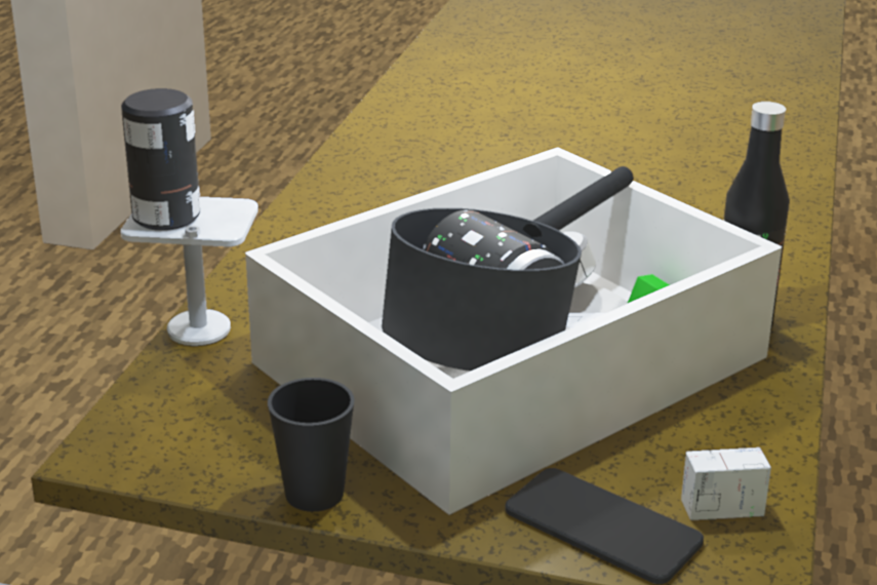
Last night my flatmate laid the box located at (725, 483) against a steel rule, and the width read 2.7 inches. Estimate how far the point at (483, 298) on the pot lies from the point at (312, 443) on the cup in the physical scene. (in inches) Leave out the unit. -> 7.6
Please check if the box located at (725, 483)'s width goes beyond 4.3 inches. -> No.
